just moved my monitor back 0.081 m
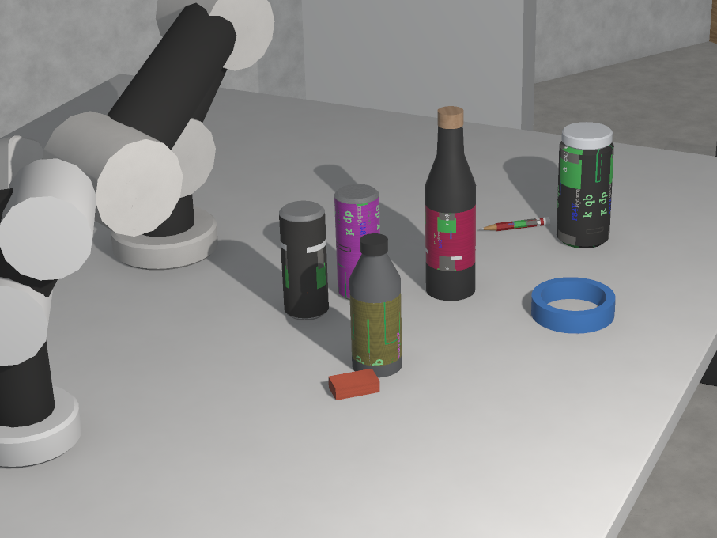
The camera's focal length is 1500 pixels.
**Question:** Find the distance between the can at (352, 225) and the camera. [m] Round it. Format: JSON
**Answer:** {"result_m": 1.8}

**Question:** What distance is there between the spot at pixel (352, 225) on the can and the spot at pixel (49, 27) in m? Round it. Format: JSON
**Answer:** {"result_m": 2.7}

